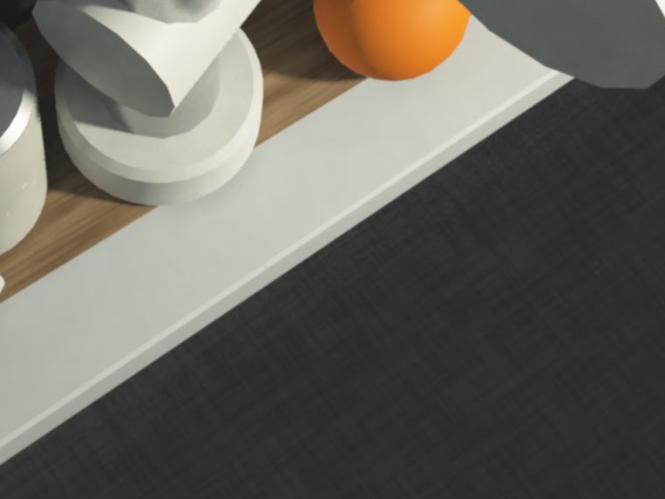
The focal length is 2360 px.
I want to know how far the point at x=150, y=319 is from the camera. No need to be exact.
roughly 100cm
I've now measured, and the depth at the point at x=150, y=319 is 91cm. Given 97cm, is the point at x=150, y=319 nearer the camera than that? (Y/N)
Y
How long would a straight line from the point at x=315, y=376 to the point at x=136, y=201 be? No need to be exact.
roughly 74cm
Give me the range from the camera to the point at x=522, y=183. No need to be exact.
roughly 170cm
